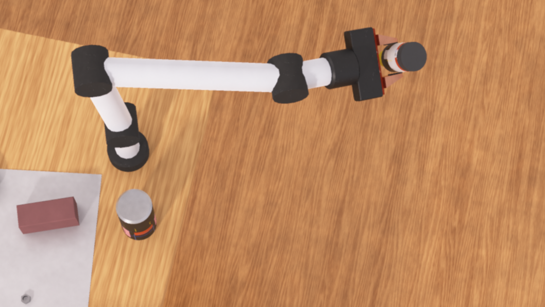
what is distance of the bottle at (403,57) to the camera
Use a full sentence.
The bottle at (403,57) is at a depth of 1.98m.
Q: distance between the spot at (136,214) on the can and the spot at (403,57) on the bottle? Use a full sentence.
A straight line from the spot at (136,214) on the can to the spot at (403,57) on the bottle would be 0.56m long.
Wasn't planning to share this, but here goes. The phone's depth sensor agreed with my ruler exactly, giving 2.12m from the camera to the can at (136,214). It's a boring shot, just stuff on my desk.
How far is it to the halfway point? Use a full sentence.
That would be 1.06m.
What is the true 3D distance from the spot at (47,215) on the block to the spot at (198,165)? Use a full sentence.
As the crow flies, the spot at (47,215) on the block to the spot at (198,165) is 1.07m.
